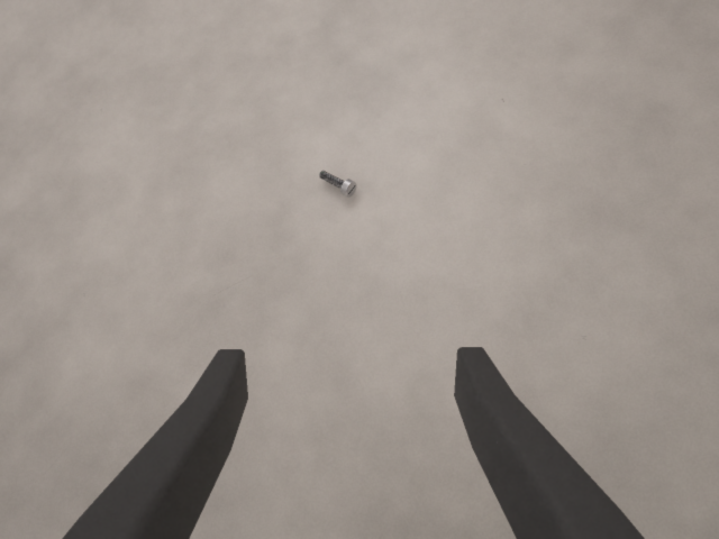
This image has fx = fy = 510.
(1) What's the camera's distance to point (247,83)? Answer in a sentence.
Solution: It's about 0.336 m away.
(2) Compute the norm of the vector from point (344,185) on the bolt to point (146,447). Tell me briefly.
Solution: Around 0.191 m, point to point.
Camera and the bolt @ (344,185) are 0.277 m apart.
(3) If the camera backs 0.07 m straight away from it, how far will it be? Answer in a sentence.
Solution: That would be 0.347 m.
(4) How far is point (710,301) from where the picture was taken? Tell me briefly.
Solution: 0.224 m.
